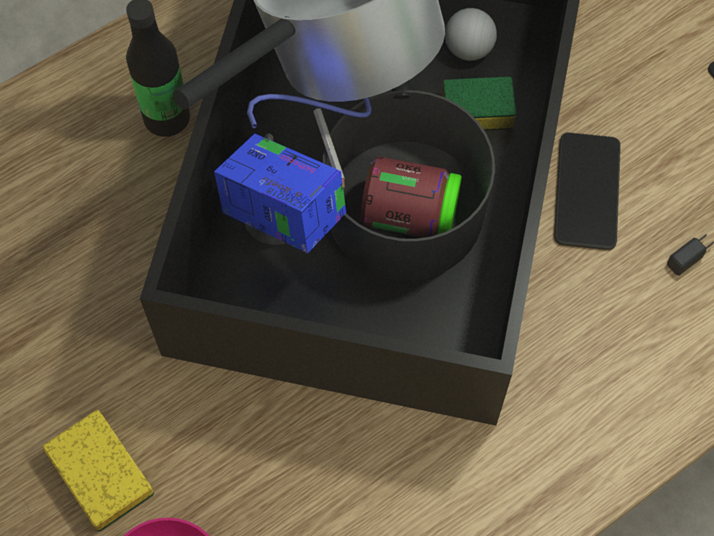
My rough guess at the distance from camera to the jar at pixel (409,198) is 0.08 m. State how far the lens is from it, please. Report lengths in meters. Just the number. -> 1.54
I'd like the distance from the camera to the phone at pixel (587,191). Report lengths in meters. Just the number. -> 1.63
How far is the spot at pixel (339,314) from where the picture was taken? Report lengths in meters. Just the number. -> 1.57
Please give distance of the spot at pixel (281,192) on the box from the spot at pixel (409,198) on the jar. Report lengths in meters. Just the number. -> 0.18
